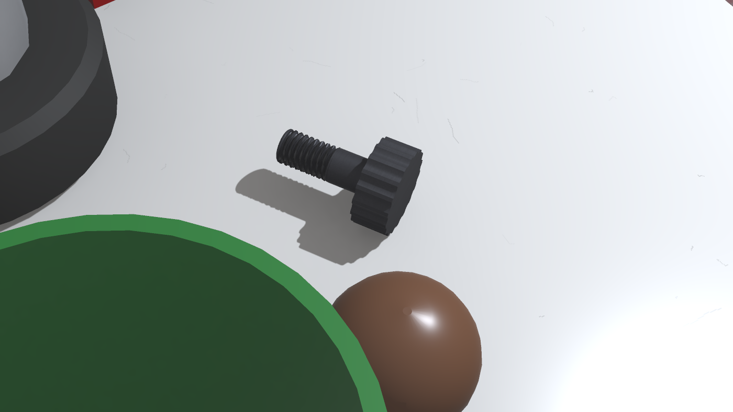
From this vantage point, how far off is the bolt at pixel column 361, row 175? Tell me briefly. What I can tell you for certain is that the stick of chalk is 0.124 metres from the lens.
Around 0.245 metres.

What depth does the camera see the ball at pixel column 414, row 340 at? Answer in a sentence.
It's about 0.192 metres away.

